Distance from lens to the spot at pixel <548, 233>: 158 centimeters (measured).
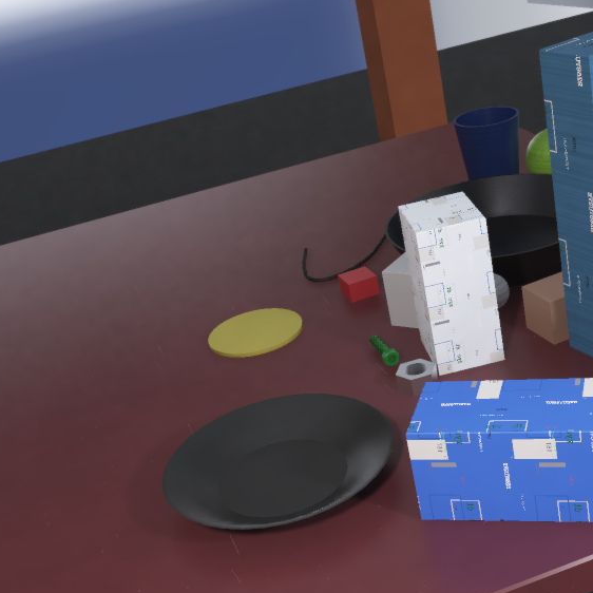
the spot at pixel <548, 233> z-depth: 158 centimeters.
